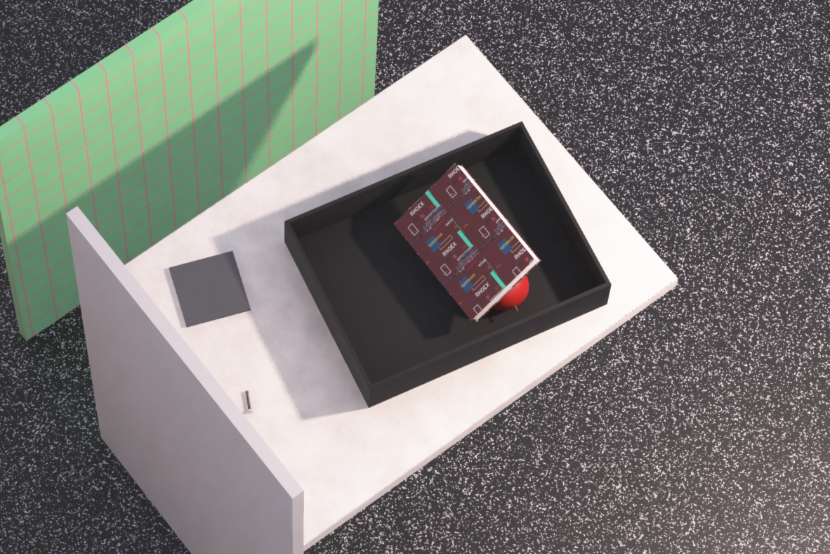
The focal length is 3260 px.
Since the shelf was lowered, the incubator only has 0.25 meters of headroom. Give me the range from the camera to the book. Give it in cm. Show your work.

Real size ≈ 20.3 cm
Endpoints: (425, 192), (507, 292)
Size in the image = √((507 - 425)² + (292 - 192)²) = 129 px
Depth = focal length · real size / size in the image = 3260 · 20.3 / 129 = 513.0 cm
